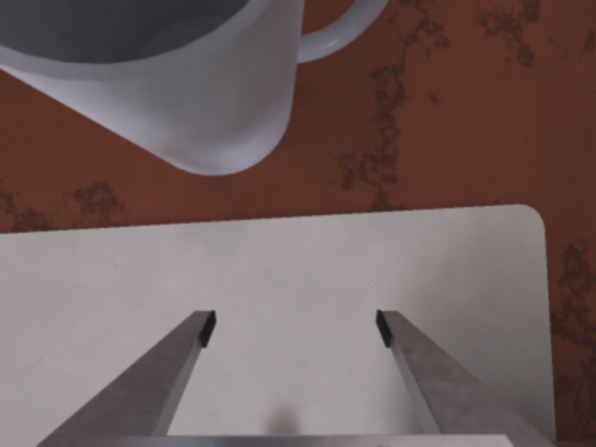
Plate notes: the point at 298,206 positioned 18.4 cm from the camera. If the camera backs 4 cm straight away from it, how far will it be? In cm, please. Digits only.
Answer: 22.4
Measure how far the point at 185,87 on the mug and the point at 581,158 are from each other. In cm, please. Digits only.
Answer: 27.5
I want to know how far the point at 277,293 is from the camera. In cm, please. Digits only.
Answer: 18.2
